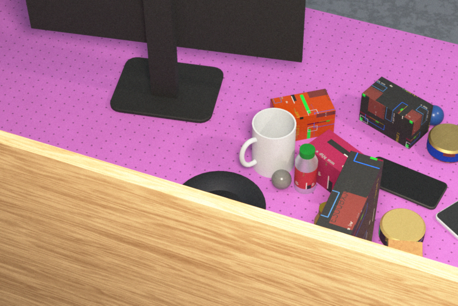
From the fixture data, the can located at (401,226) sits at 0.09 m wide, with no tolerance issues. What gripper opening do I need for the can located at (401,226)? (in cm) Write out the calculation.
Physical span = 9.0 cm, as given
There's nothing to calculate: the width is 9.0 cm.
